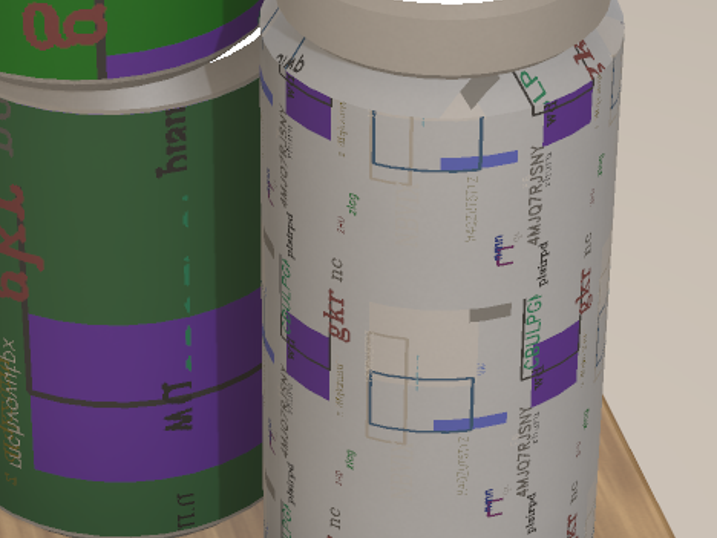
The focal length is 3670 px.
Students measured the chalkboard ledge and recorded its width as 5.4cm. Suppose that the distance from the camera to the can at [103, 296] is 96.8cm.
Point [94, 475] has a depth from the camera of 100.3cm.
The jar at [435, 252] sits 89.1cm from the camera.
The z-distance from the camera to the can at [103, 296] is 96.8cm.
